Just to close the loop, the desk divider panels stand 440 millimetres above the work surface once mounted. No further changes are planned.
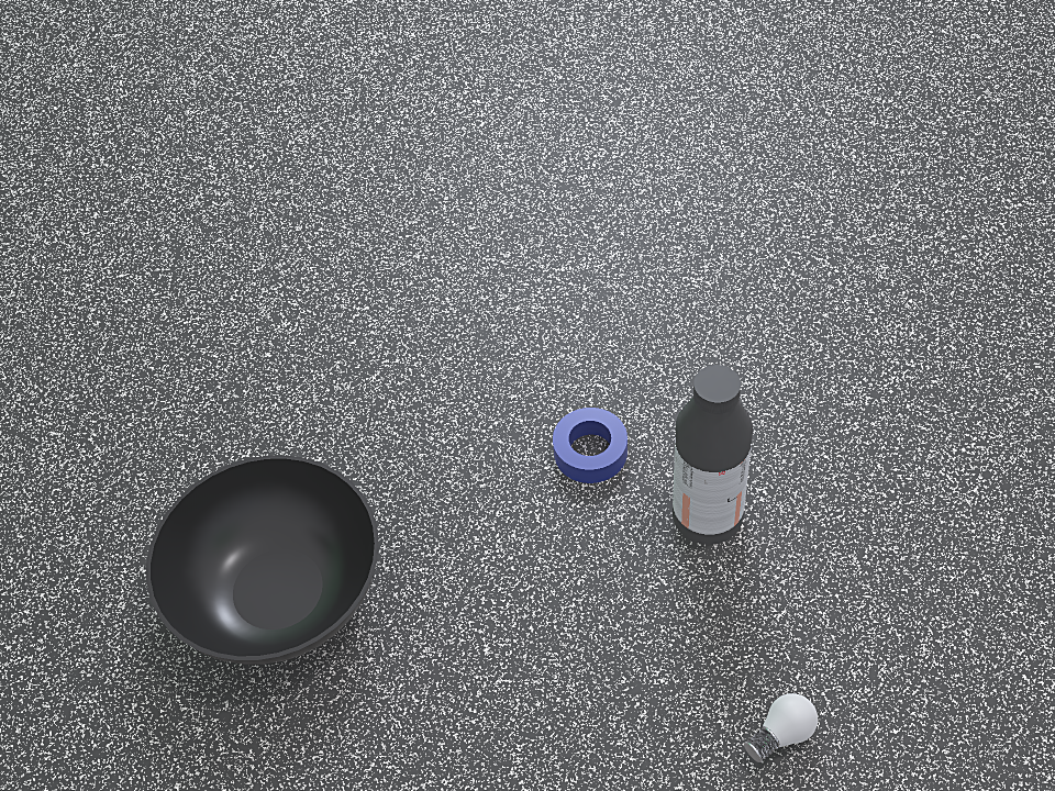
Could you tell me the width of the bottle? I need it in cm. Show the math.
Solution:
Distance ≈ 99.1 cm
Edge pixels: (674, 451), (750, 458)
Size in the image = √((750 - 674)² + (458 - 451)²) = 76 px
Focal length ≈ 1470 px
Actual size = distance · size in the image / focal length = 99.1 · 76 / 1470 = 5.1 cm
